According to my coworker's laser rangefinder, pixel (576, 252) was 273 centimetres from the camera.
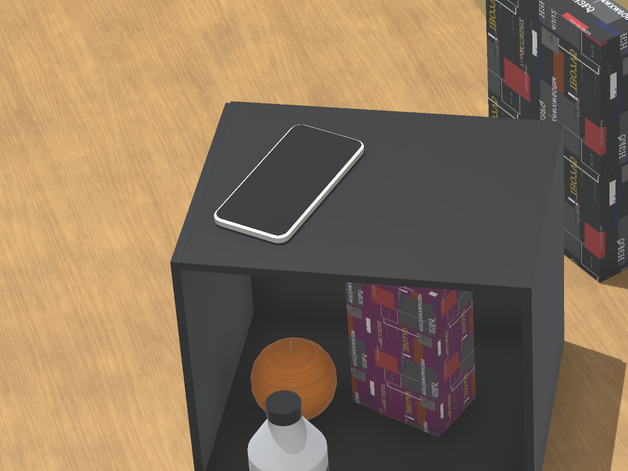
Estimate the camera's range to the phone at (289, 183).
244 centimetres from the camera.
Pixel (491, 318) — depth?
That's 265 centimetres.
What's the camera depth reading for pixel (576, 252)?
273 centimetres.
